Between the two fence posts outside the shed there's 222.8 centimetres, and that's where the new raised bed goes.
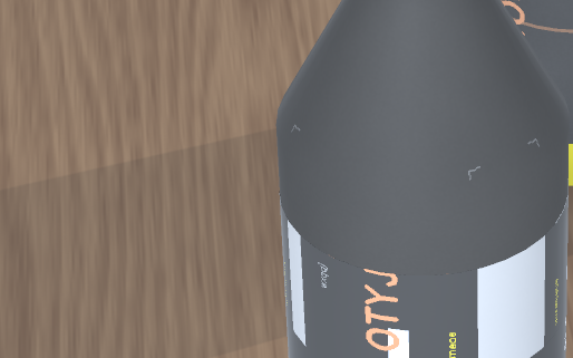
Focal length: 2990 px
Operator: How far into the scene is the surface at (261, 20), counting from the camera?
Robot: 93.5 centimetres
